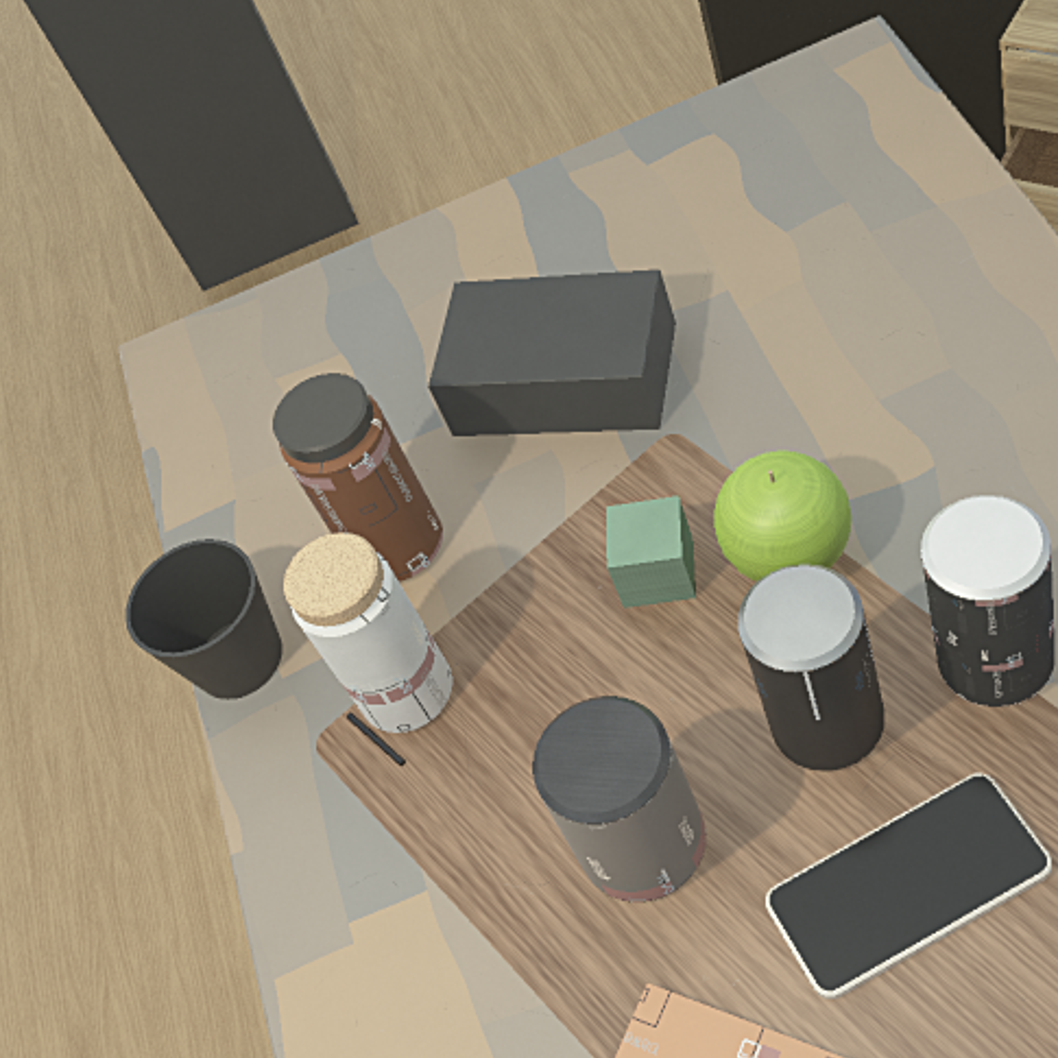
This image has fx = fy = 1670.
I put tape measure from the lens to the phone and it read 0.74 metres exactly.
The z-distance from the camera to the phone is 0.74 metres.
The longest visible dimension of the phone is 0.118 metres.
